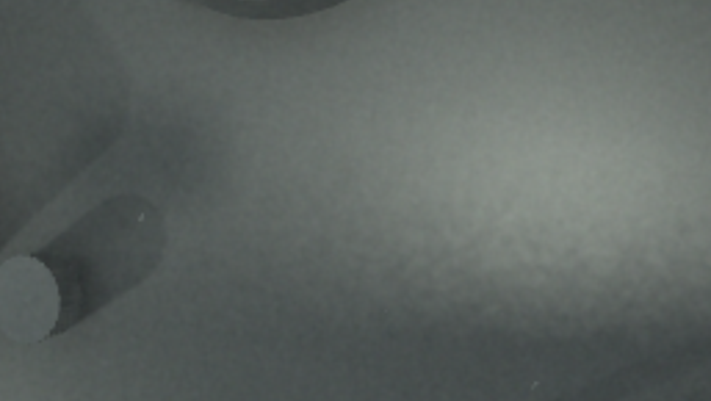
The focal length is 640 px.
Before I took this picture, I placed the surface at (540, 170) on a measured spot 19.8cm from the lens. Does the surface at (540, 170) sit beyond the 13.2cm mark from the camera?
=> Yep.
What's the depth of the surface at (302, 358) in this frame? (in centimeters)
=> 20cm.
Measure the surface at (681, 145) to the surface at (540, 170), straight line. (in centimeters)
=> 5.2cm.
